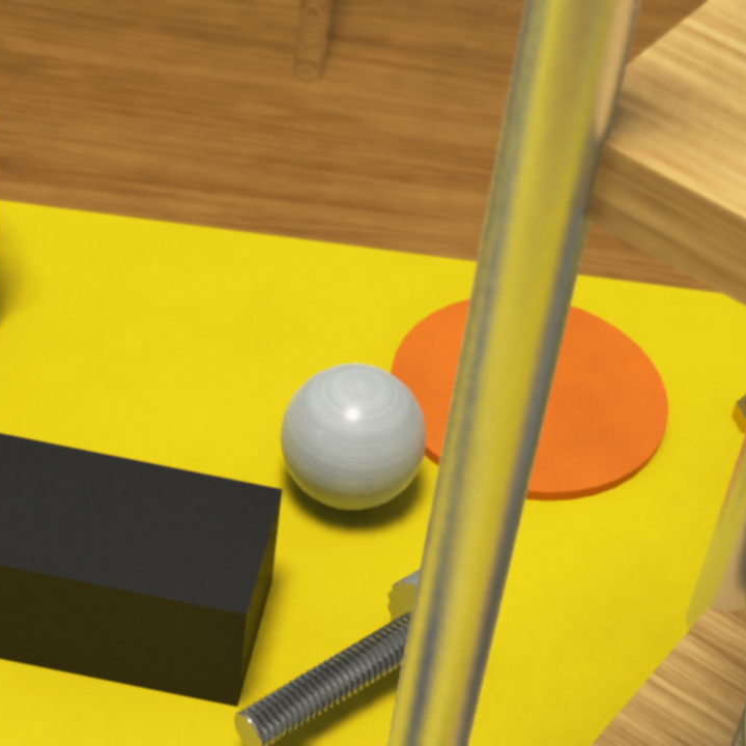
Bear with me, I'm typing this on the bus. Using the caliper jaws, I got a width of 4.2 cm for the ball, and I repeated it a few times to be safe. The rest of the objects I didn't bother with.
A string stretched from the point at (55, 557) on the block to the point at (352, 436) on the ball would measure 9.5 cm.
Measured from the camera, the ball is 58.2 cm away.
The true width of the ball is 4.2 cm.
